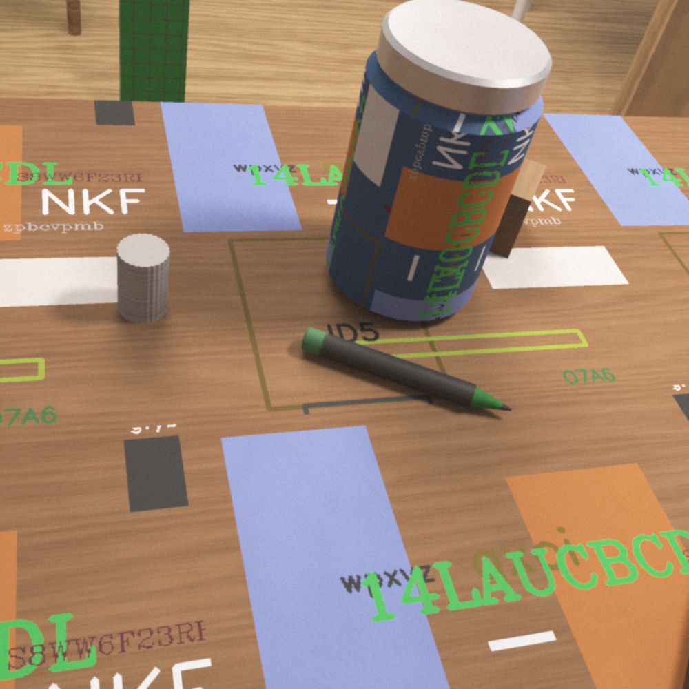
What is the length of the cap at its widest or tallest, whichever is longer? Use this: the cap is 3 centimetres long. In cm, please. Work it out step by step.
Real span = 3.0 cm (your figure)
There's nothing to calculate: the length is 3.0 cm.
